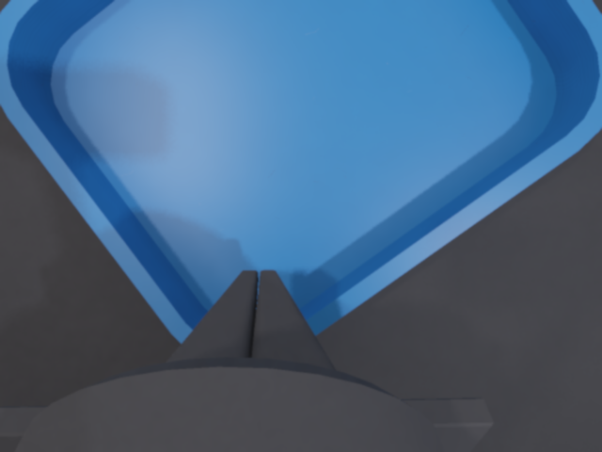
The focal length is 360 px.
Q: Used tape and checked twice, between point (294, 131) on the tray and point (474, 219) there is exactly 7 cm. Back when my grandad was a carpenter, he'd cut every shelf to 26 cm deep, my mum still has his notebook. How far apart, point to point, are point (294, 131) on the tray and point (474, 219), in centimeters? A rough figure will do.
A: 7
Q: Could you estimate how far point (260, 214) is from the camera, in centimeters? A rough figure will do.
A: 14
